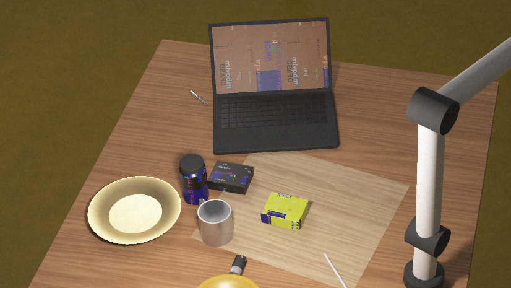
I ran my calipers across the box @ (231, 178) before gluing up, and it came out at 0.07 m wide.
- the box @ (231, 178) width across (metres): 0.07
